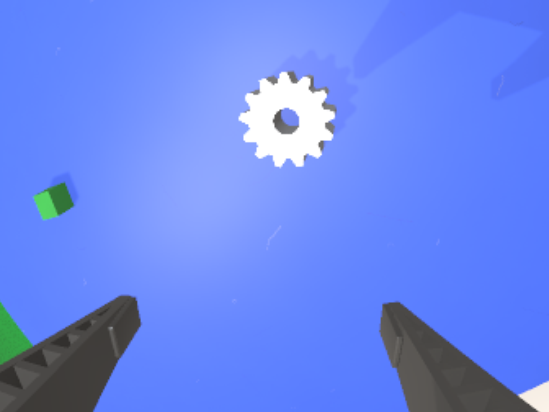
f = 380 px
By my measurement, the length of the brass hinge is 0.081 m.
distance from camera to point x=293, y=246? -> 0.244 m
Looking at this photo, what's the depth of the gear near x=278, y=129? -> 0.195 m
